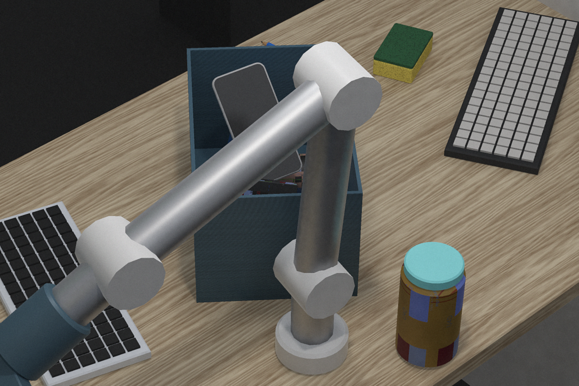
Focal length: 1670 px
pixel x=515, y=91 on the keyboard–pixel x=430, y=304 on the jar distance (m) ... 0.55
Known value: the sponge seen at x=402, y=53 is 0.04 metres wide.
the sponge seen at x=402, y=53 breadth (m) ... 0.04
